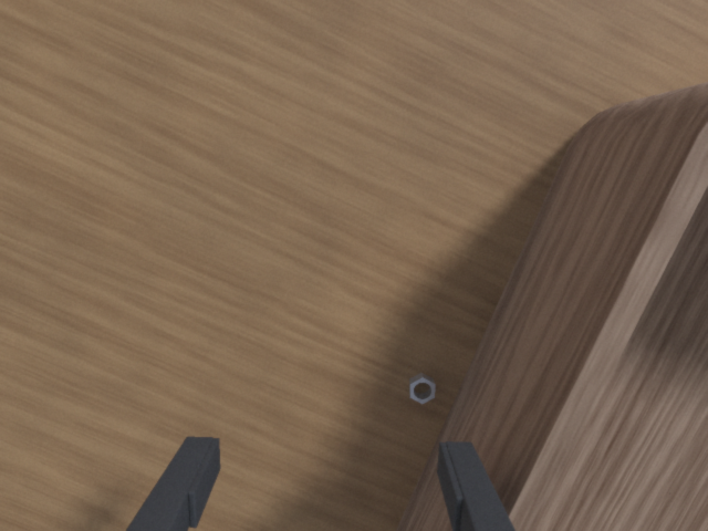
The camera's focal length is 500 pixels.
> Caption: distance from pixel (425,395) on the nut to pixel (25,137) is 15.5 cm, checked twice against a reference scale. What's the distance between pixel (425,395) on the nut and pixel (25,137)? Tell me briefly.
No need to estimate: it's 15.5 cm.
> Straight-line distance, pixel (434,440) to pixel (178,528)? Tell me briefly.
Straight line: 10.1 cm.
